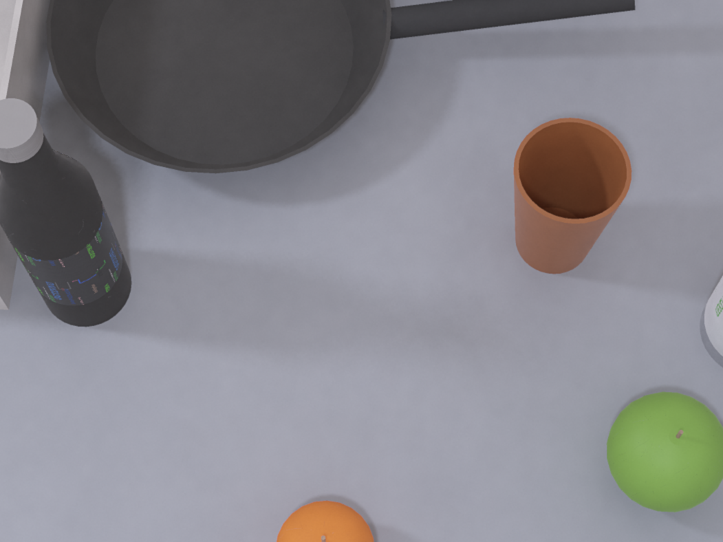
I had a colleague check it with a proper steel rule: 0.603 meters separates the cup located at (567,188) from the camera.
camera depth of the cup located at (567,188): 0.603 meters
